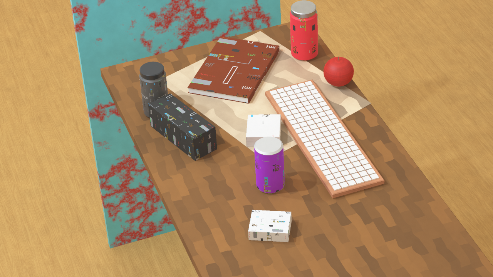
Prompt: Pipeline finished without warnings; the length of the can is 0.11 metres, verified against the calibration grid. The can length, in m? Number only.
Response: 0.11

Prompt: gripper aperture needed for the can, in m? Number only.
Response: 0.05

